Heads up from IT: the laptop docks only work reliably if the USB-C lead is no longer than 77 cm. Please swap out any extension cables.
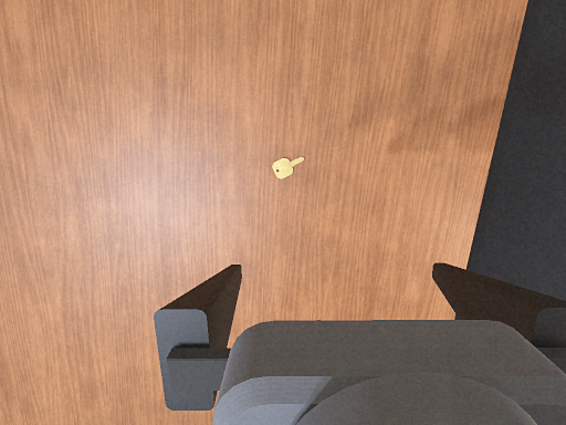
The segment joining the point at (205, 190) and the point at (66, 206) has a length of 19.2 cm.
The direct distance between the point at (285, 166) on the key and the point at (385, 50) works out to 18.4 cm.
